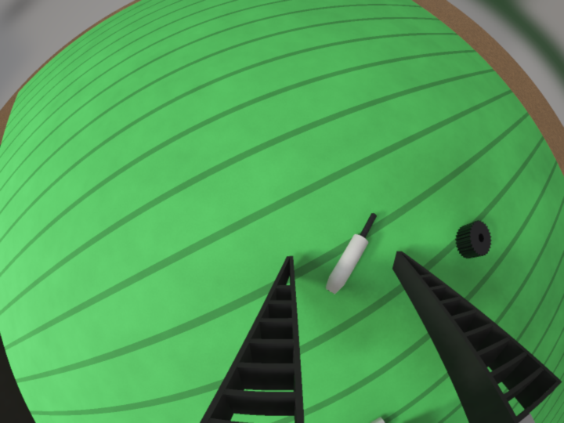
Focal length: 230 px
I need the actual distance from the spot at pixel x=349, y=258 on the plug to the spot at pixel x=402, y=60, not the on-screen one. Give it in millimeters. It's about 211 millimeters.
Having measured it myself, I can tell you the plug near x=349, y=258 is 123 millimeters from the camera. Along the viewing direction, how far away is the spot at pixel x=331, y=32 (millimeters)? The camera is 195 millimeters from the spot at pixel x=331, y=32.
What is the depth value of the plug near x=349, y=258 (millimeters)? That's 123 millimeters.
